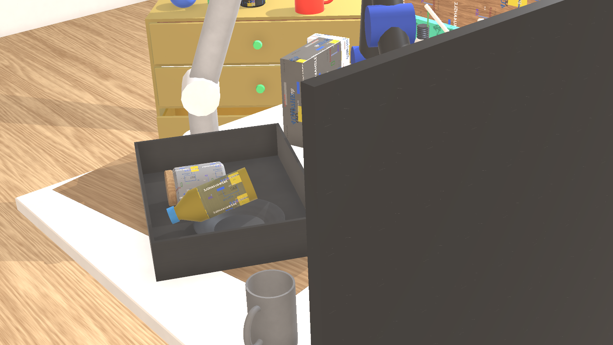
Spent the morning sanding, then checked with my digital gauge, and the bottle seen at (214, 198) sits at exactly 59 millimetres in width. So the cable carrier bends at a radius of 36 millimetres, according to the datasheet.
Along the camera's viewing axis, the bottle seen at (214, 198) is 1490 millimetres out.
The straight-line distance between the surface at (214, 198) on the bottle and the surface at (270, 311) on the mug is 361 millimetres.
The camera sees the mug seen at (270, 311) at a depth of 1181 millimetres.
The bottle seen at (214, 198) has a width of 59 millimetres.
